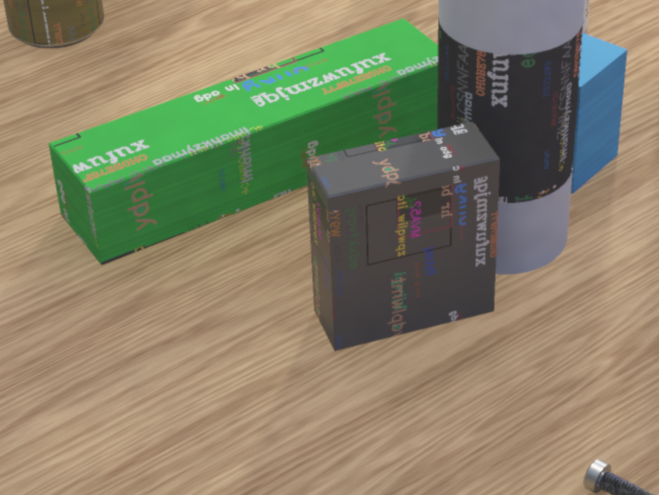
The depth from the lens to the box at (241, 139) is 75 cm.
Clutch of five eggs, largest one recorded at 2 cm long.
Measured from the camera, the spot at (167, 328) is 71 cm away.
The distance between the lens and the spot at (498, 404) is 67 cm.
